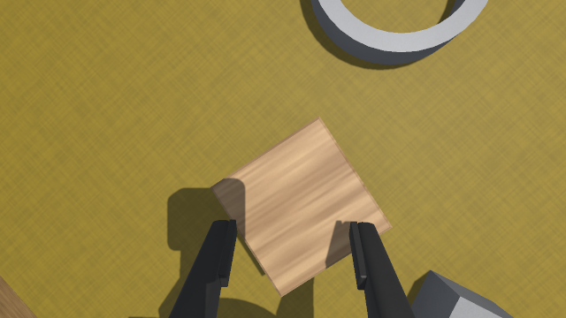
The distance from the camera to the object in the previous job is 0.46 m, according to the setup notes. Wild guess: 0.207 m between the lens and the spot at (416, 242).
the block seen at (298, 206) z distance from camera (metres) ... 0.149
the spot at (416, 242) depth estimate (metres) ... 0.202
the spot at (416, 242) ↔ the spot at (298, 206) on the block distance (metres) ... 0.093
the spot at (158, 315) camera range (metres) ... 0.212
